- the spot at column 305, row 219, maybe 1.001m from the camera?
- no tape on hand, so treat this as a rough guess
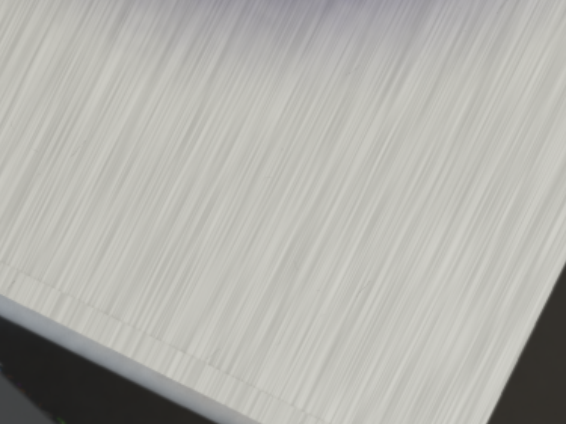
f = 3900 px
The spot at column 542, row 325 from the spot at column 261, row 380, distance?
Roughly 0.558m.
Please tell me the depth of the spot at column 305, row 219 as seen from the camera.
Roughly 0.863m.
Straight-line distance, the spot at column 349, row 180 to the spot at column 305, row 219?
Roughly 0.013m.
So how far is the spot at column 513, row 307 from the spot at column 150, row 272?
Roughly 0.081m.
